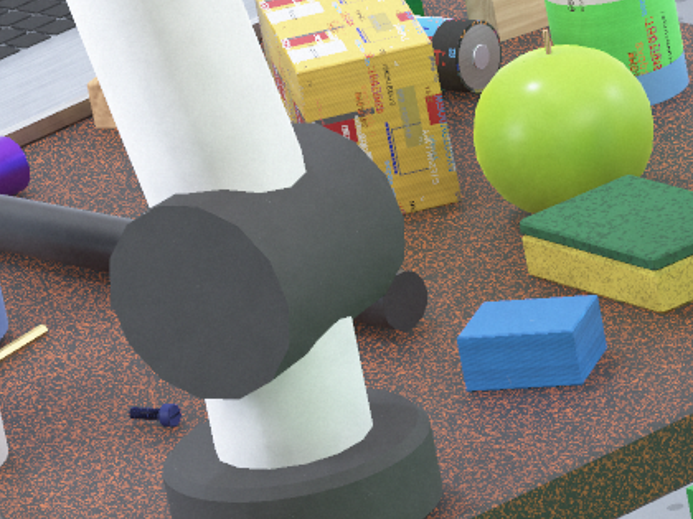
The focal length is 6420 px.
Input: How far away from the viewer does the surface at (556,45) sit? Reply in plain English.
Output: Close to 9.4 feet.
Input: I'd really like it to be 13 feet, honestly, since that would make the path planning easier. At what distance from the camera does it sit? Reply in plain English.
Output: Depth: 9.4 feet.
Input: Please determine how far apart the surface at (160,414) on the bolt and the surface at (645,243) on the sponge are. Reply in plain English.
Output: The distance is about 0.7 feet.
